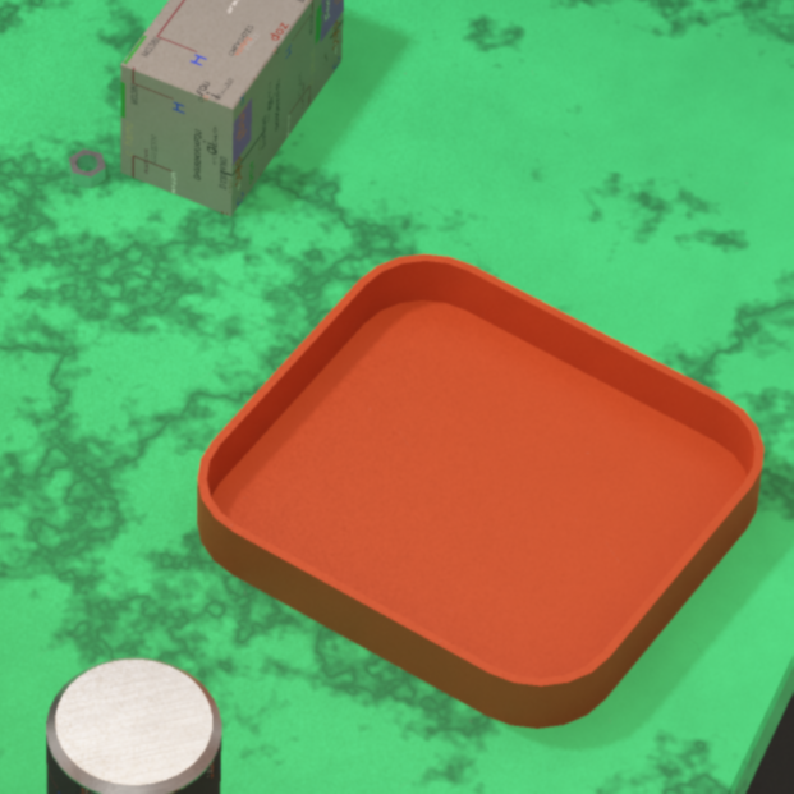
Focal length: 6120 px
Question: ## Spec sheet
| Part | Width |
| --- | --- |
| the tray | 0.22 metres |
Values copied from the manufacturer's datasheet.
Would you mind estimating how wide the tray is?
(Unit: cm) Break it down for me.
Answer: True span ≈ 22.0 cm, as given
Answer: 22.0 cm
